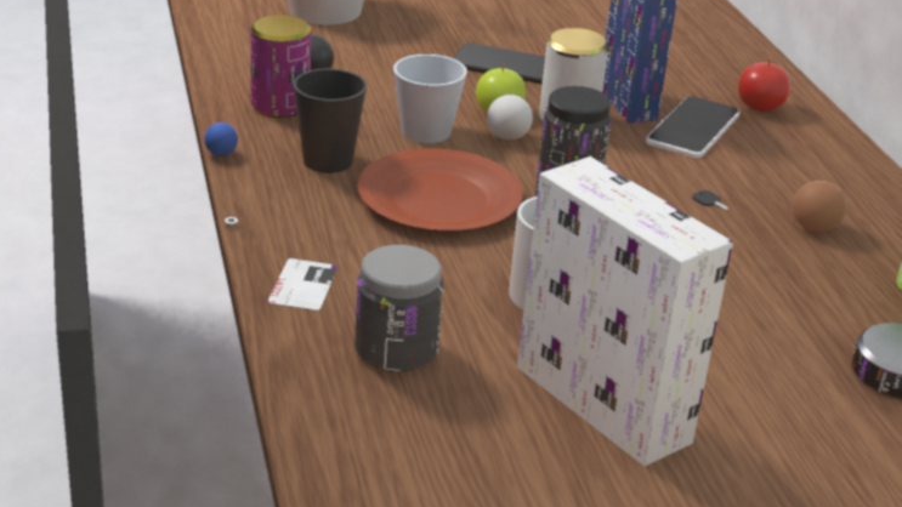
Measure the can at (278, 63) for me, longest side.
roughly 0.13 meters
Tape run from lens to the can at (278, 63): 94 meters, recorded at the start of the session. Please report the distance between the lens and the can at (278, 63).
Roughly 1.81 meters. The 94 meters figure must have the wrong number or unit.
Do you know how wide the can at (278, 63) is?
roughly 0.07 meters
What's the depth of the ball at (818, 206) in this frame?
roughly 1.62 meters
